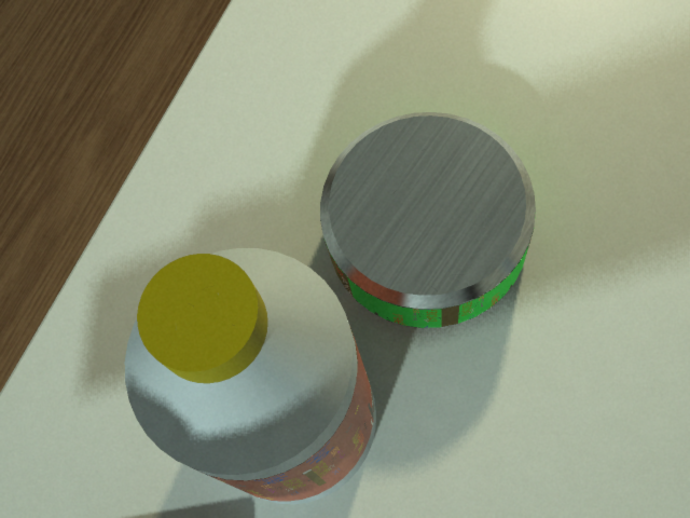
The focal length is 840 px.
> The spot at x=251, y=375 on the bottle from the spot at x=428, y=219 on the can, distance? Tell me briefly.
Around 13 cm, point to point.
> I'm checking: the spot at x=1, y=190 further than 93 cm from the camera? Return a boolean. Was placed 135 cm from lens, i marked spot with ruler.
True
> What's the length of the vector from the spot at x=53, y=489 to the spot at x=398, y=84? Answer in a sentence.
It comes to 23 cm.
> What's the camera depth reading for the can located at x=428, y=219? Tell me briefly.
33 cm from the camera.
